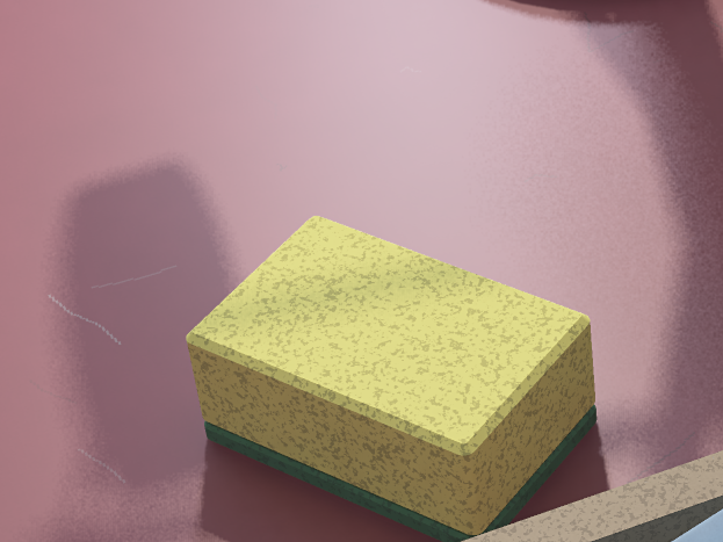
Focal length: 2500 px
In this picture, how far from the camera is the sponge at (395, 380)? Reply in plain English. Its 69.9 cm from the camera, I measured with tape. The camera is separated from the sponge at (395, 380) by 69.9 cm.
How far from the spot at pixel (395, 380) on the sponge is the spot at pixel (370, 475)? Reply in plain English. The spot at pixel (395, 380) on the sponge and the spot at pixel (370, 475) are 3 cm apart.
